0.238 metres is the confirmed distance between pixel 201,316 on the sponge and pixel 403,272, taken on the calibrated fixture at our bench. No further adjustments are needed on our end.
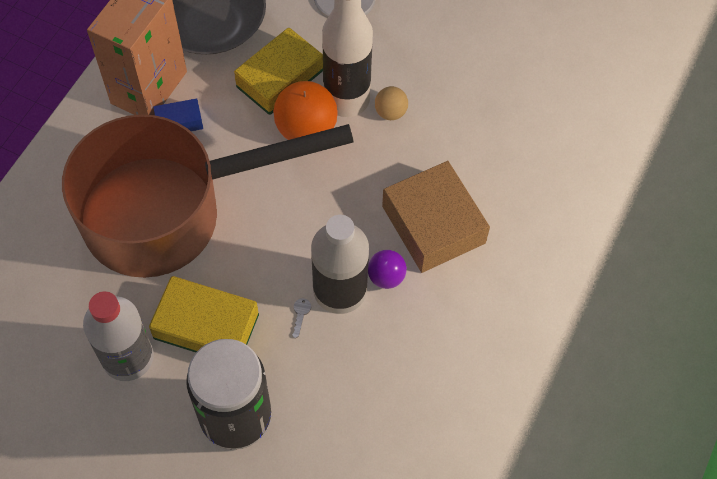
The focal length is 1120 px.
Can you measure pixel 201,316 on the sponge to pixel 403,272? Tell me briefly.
0.238 metres
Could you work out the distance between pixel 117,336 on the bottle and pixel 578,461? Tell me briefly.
Straight line: 0.52 metres.
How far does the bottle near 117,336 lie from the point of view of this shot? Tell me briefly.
1.175 metres from the camera.
